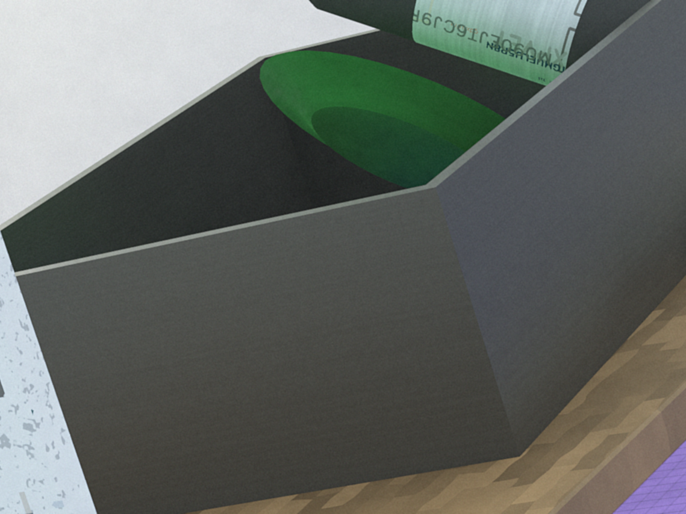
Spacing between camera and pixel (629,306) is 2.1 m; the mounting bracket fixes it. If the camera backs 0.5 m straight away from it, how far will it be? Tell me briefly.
That would be 2.6 m.
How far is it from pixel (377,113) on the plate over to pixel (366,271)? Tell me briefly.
The direct distance between pixel (377,113) on the plate and pixel (366,271) works out to 0.33 m.
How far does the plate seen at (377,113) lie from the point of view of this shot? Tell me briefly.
The plate seen at (377,113) sits 2.22 m from the camera.
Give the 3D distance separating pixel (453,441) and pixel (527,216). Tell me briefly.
The straight-line distance between pixel (453,441) and pixel (527,216) is 0.15 m.
